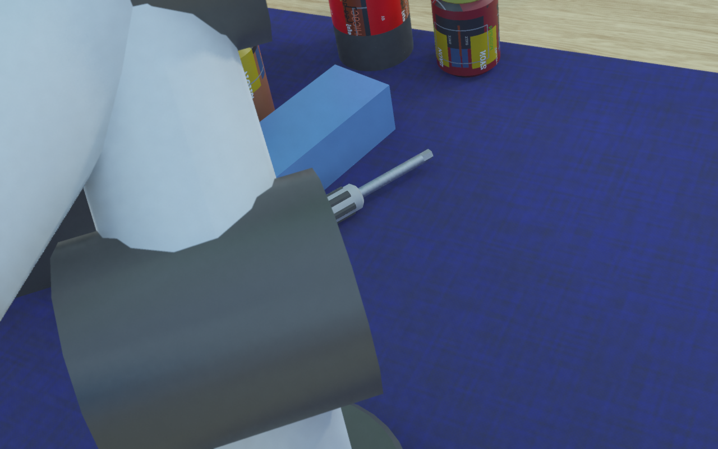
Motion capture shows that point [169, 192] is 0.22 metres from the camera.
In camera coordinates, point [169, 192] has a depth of 0.22 metres.
